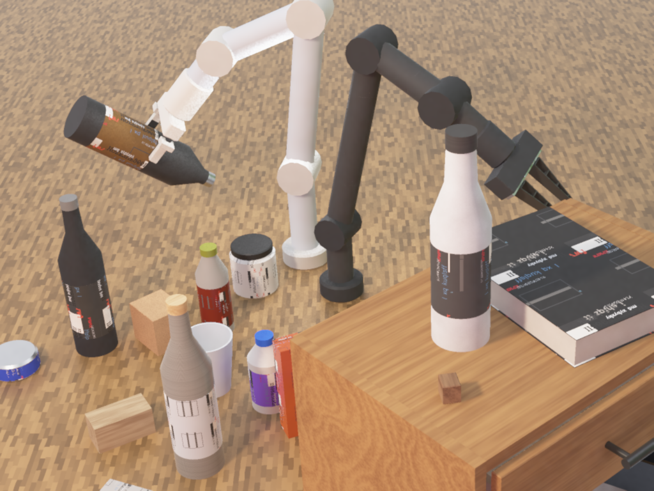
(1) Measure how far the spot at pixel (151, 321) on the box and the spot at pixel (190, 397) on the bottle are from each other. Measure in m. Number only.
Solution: 0.36
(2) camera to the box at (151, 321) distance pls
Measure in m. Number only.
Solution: 1.94
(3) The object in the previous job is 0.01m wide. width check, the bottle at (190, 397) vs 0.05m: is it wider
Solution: Yes
